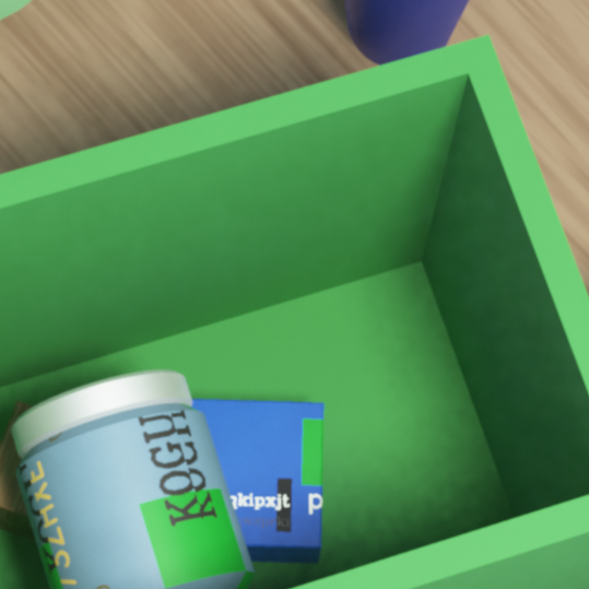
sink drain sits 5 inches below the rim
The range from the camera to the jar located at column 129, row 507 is 40 inches.
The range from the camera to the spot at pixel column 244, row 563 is 41 inches.
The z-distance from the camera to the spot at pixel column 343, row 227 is 44 inches.
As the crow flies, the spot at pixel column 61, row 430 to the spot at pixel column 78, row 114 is 9 inches.
